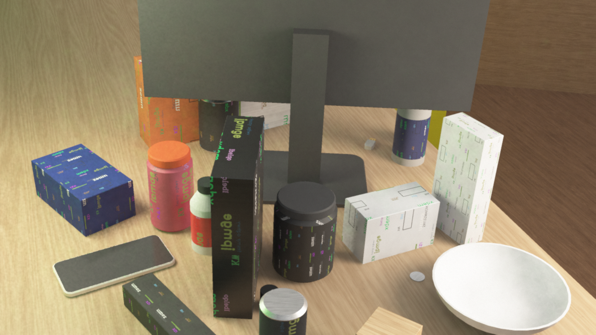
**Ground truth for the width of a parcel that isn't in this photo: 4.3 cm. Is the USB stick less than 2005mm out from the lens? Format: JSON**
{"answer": true}

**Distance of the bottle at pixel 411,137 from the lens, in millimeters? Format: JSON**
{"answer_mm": 1296}

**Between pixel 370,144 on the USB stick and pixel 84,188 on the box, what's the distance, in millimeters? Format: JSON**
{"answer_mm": 546}

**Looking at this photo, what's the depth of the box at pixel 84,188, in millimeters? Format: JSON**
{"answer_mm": 1095}

